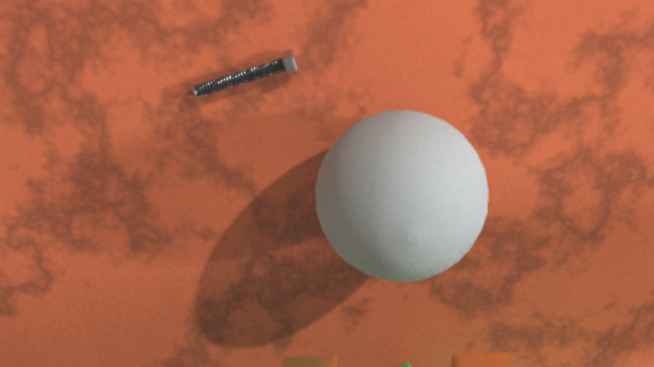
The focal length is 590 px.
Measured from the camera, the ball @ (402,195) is 138 millimeters away.
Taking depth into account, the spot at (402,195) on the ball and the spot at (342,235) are 20 millimeters apart.
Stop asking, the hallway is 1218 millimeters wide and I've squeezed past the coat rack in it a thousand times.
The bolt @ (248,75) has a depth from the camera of 165 millimeters.
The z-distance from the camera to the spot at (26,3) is 161 millimeters.
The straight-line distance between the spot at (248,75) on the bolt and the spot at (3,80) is 71 millimeters.
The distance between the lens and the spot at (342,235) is 148 millimeters.
